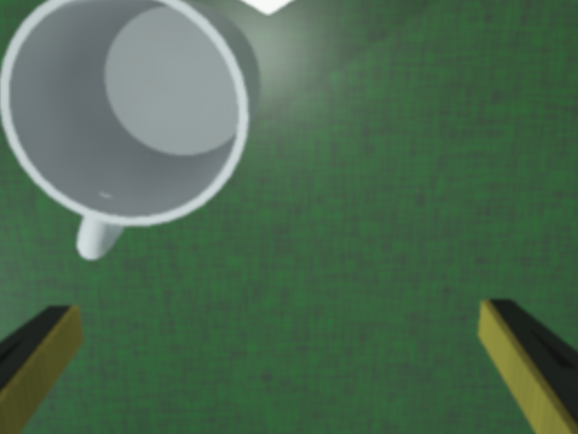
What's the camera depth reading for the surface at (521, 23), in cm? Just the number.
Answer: 26.6
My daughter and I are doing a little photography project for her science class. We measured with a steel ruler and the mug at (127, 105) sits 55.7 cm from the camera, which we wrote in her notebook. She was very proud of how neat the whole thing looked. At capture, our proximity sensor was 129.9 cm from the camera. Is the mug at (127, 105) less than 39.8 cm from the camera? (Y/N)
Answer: N.
